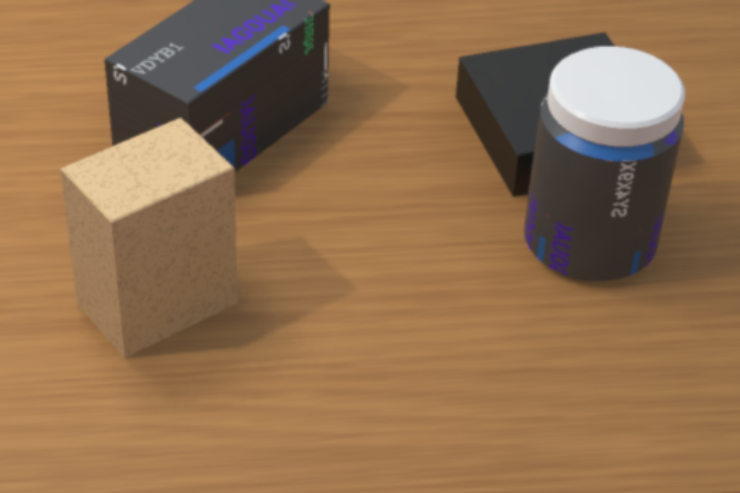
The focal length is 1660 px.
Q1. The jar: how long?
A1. 121 mm

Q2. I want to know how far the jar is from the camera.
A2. 817 mm

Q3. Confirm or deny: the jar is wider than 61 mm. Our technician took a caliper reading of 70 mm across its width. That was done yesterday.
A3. yes

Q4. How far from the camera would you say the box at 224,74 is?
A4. 886 mm

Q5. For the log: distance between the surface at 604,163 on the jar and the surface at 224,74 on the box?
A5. 210 mm

